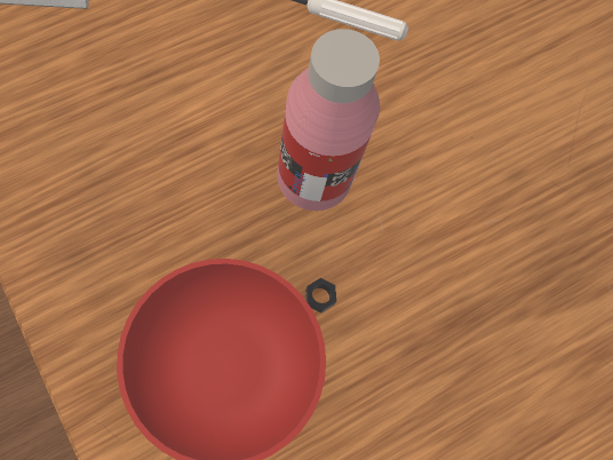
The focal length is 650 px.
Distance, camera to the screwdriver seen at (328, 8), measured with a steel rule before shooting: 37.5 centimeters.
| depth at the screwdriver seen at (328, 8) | 37.5 centimeters. |
